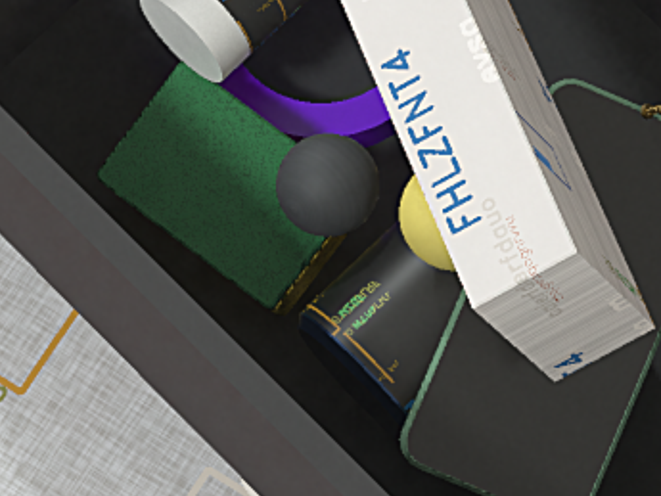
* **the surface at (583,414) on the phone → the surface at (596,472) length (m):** 0.02
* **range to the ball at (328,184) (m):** 1.84
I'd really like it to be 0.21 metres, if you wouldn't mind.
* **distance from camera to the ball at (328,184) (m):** 1.84
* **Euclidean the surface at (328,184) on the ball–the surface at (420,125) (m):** 0.13
